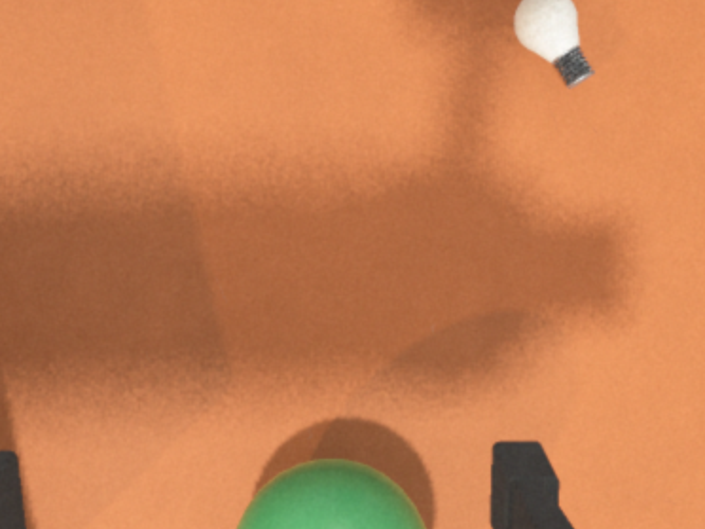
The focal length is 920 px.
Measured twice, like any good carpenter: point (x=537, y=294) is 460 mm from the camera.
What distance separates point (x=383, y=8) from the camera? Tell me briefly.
The depth is 470 mm.
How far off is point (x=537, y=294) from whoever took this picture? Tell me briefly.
Depth: 460 mm.
